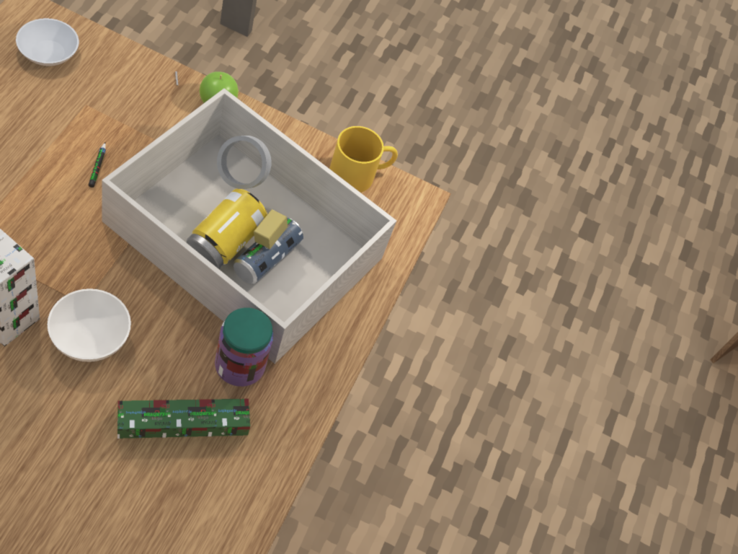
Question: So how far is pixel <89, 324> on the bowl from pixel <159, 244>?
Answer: about 18 cm

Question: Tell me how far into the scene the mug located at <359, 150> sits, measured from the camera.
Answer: about 206 cm

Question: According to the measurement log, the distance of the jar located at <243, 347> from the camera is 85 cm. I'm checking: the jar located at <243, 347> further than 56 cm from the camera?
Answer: yes

